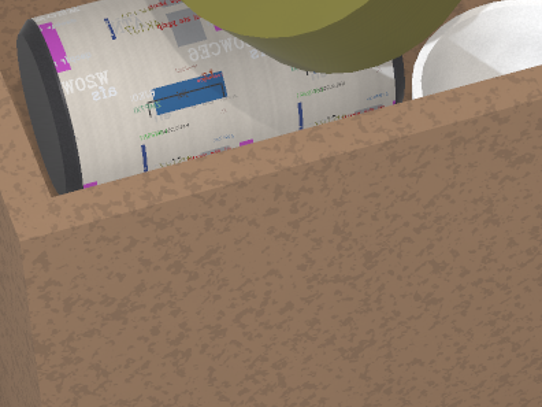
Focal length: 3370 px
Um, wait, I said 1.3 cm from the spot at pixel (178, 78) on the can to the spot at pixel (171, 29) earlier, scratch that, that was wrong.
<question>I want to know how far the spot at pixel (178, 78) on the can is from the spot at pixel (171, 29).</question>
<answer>They're about 1.7 cm apart.</answer>
